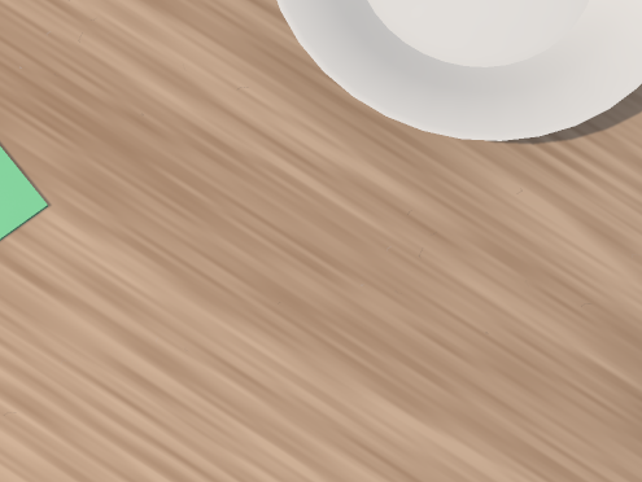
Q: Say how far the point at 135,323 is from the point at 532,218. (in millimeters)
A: approximately 159 mm
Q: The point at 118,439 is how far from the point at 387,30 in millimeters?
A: approximately 195 mm
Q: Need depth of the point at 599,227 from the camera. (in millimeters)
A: approximately 1088 mm
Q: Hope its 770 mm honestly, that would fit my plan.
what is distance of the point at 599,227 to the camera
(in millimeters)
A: approximately 1088 mm
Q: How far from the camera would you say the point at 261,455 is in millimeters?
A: approximately 1048 mm
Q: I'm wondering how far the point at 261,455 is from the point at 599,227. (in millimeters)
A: approximately 161 mm
